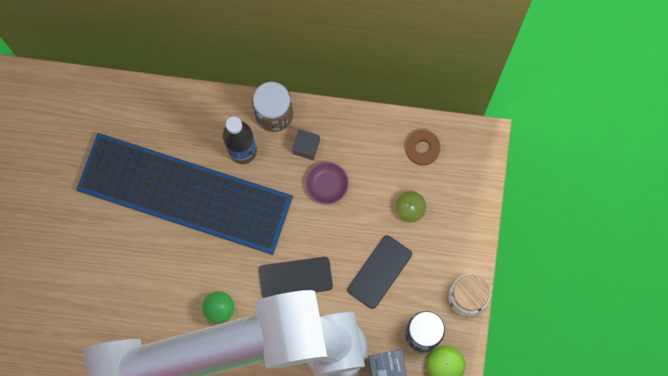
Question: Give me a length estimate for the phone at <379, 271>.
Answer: 0.15m

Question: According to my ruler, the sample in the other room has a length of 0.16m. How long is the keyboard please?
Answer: 0.43m

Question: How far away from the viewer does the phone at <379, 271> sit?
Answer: 2.73m

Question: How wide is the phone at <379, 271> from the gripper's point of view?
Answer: 0.07m

